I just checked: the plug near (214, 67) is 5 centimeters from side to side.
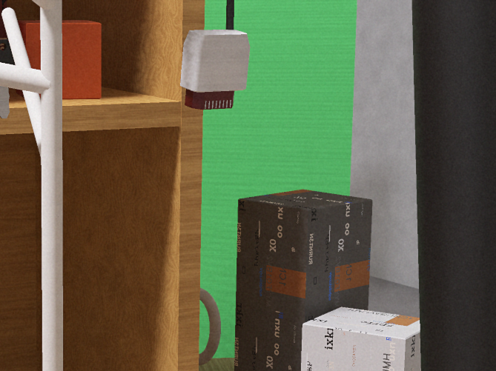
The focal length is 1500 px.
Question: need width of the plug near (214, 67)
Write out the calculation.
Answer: Physical size ≈ 5.0 cm (from the question)
Answer: 5.0 cm
